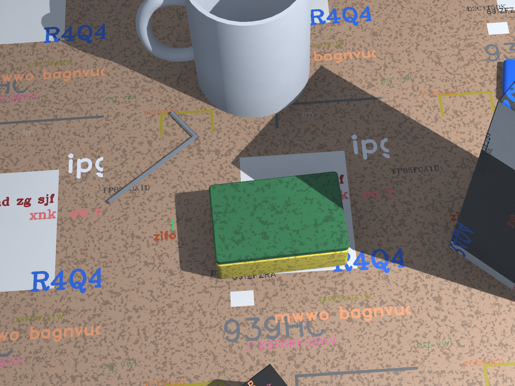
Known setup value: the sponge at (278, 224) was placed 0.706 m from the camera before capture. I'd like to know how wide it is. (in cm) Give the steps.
Distance ≈ 70.6 cm, as given
Edge pixels: (212, 232), (344, 217)
Apparent span = sqrt((344 - 212)^2 + (232 - 217)^2) = 133 px
Focal length ≈ 990 px
True span = distance * apparent span / focal length = 70.6 * 133 / 990 = 9.5 cm
